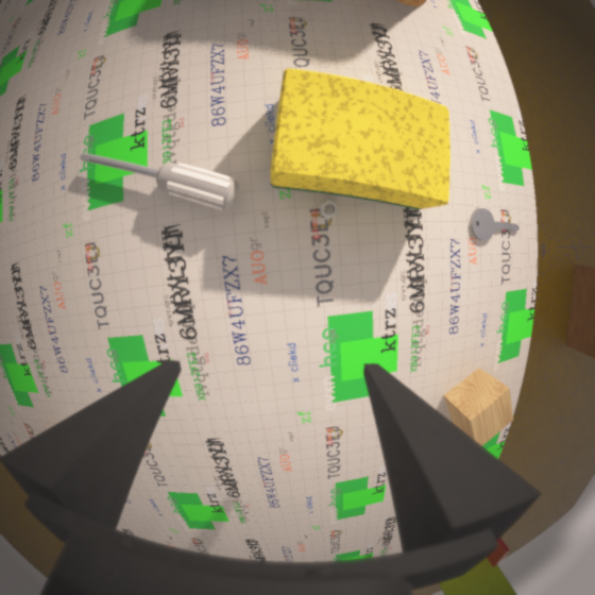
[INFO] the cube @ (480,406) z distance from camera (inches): 7
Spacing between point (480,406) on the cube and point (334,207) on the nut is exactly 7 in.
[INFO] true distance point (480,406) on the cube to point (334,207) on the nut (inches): 7
